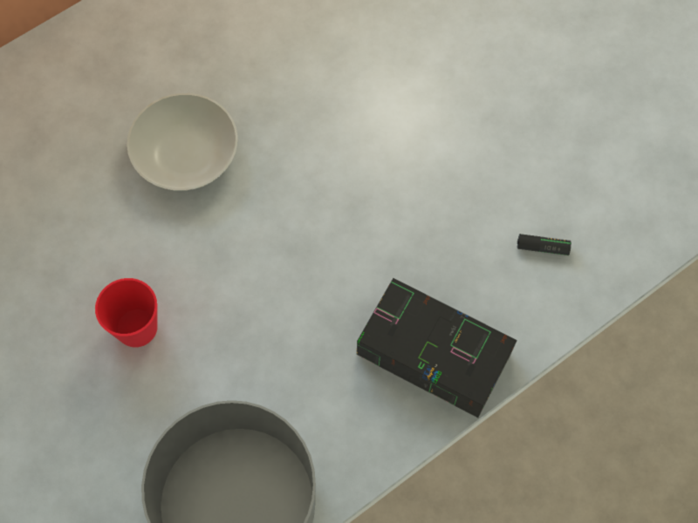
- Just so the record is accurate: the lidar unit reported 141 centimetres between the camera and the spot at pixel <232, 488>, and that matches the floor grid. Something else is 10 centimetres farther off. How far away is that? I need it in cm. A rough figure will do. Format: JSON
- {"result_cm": 151}
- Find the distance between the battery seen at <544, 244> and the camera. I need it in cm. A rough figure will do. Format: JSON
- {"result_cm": 152}
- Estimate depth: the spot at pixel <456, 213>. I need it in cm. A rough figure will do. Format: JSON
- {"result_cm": 156}
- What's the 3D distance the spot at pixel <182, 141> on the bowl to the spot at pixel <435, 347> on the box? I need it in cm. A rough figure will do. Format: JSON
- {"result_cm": 48}
